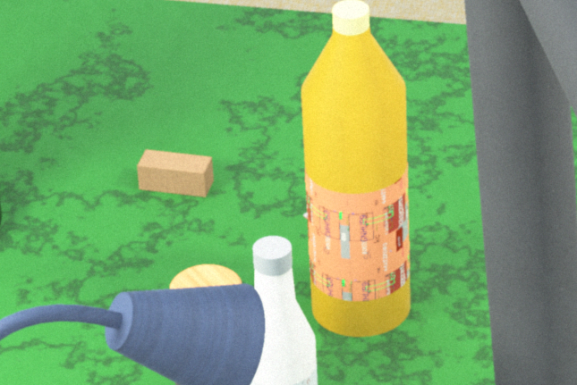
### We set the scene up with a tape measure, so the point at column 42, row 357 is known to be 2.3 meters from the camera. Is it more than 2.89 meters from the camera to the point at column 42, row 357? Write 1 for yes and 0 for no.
0

